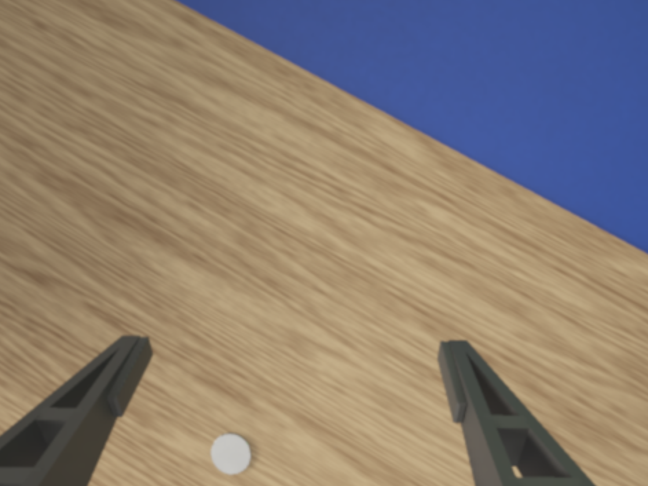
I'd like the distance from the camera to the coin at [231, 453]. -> 22.4cm.
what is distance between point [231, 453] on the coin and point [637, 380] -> 19.2cm.
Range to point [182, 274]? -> 22.7cm.
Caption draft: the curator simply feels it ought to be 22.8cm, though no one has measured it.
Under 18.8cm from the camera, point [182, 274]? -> No.
